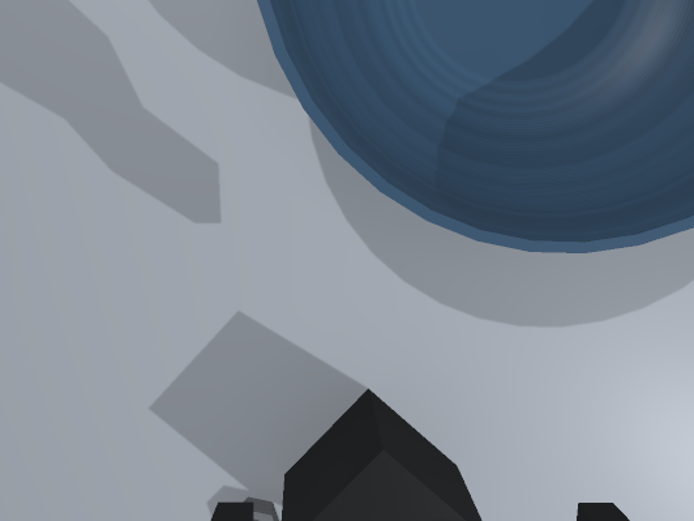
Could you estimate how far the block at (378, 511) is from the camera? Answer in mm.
185

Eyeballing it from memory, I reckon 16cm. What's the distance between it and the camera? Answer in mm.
185

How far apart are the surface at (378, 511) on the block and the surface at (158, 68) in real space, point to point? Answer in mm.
152

